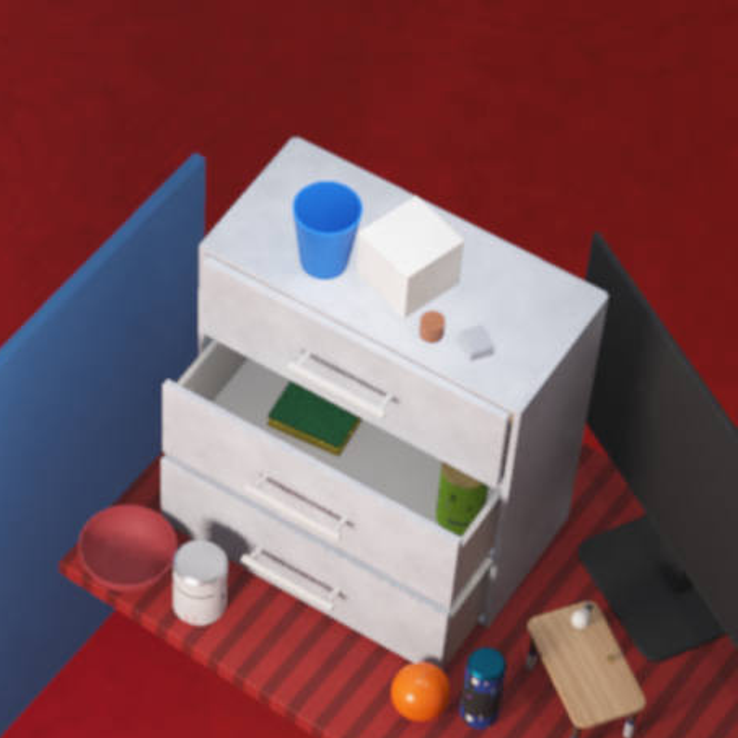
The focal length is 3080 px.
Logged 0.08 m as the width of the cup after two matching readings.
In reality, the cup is 0.08 m wide.
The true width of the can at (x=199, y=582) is 0.07 m.
